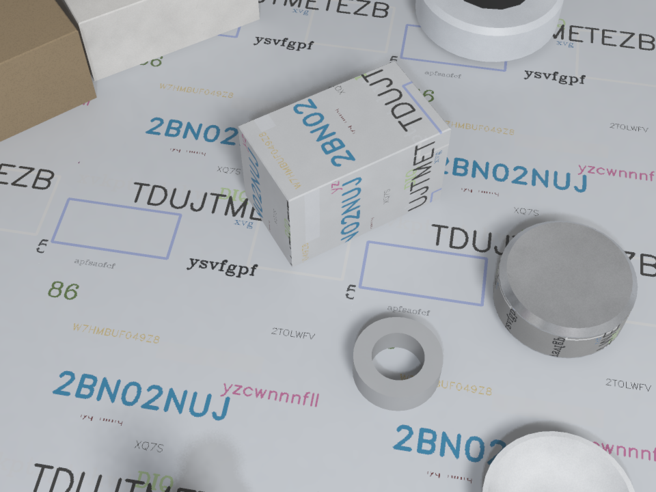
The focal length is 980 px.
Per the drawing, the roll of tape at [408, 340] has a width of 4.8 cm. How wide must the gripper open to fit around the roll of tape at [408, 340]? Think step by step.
True size = 4.8 cm (given)
There's nothing to calculate: the width is 4.8 cm.
